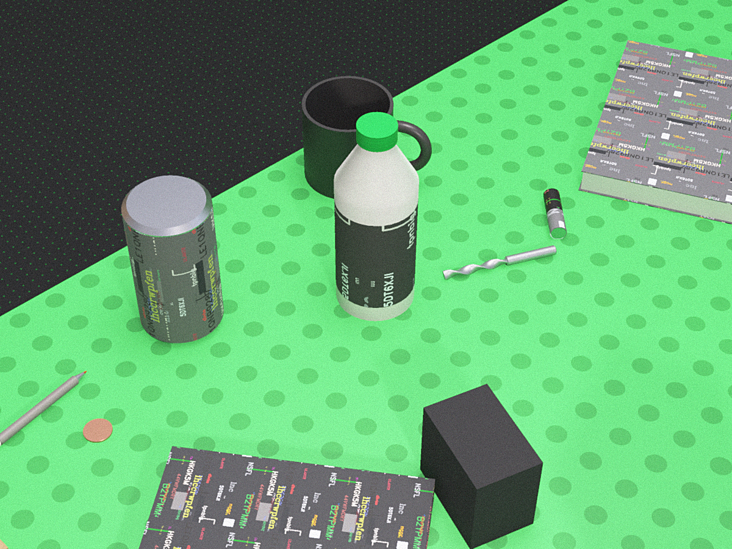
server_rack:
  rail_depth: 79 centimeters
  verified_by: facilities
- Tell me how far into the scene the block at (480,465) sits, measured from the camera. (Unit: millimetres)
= 836
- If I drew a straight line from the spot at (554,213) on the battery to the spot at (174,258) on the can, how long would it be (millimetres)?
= 340
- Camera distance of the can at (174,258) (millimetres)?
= 935
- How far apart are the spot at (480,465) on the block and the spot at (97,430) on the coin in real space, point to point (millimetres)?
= 289
